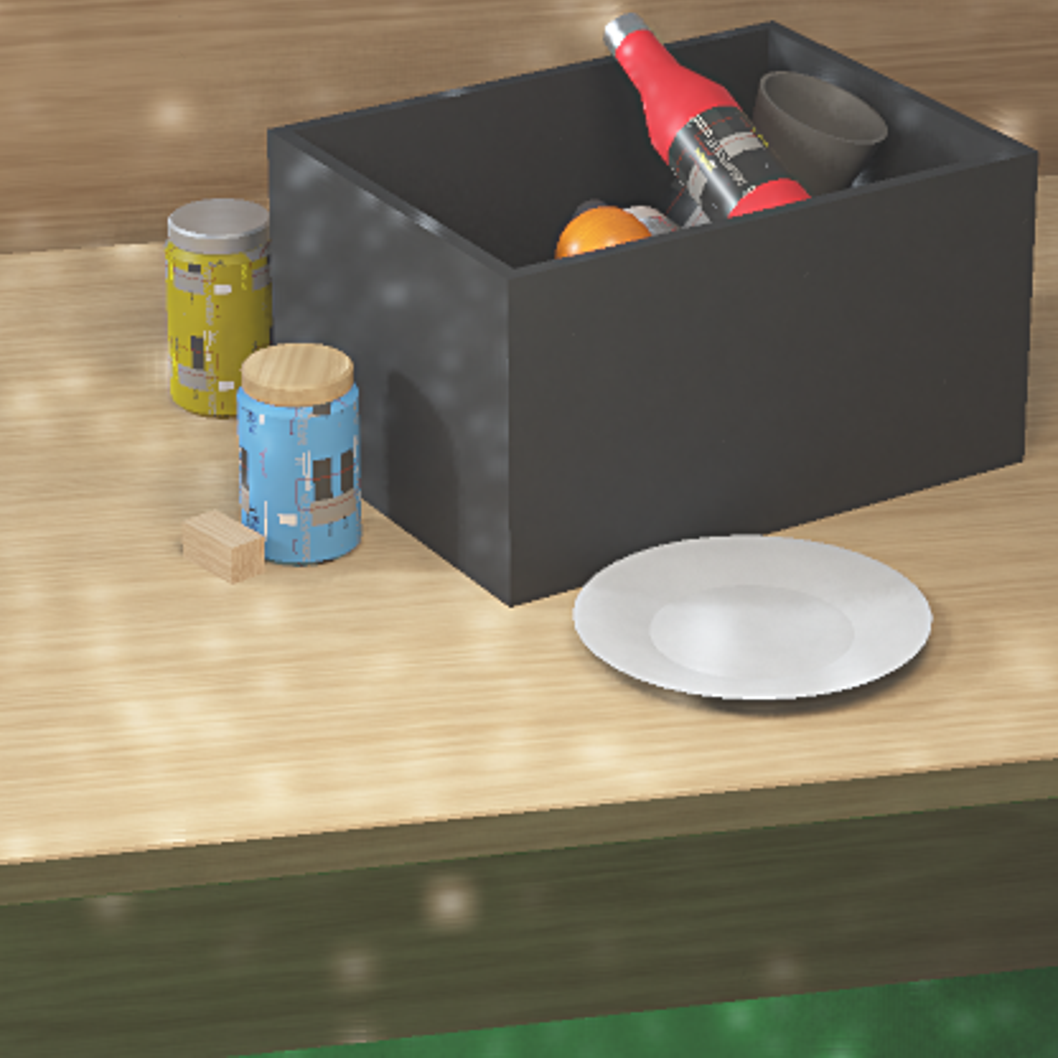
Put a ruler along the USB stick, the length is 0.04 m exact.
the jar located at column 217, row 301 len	0.15 m
